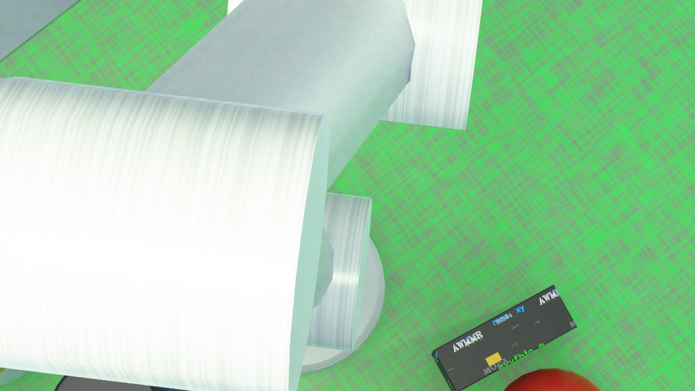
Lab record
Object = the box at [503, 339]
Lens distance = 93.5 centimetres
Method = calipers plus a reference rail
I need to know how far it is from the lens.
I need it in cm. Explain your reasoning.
Distance from the camera ~ 93.5 cm, as given
Answer: 93.5 cm
